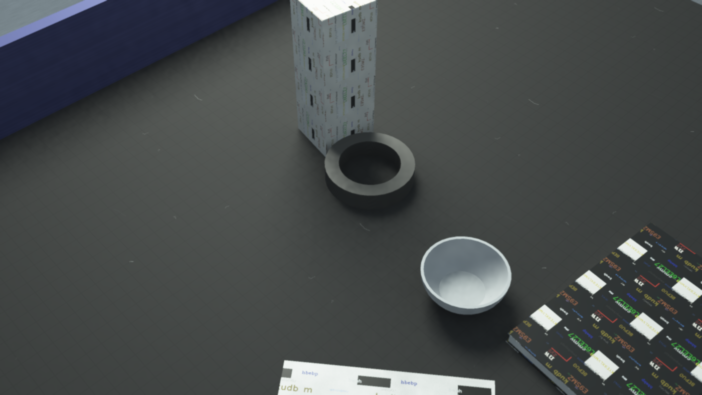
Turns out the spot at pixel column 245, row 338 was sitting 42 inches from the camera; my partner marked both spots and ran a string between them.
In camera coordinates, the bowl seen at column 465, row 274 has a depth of 45 inches.
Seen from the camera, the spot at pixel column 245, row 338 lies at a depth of 42 inches.
